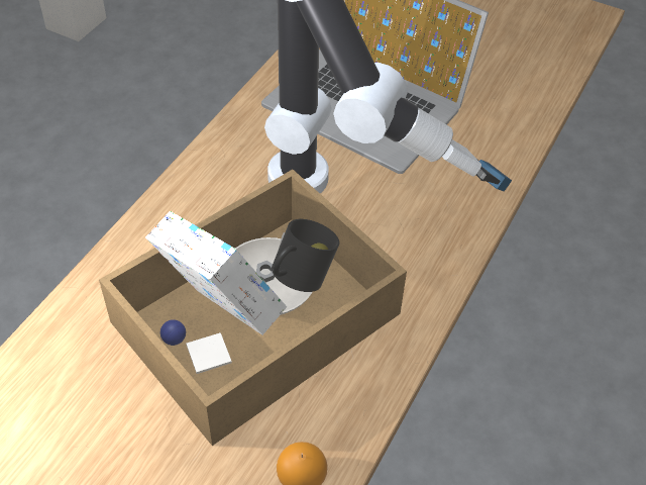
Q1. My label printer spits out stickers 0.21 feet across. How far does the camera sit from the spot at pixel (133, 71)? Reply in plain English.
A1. 10.1 feet, roughly.

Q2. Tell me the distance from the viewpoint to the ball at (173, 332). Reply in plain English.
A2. Depth: 4.9 feet.

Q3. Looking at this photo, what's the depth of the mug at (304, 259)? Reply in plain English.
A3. I'd say 4.8 feet.

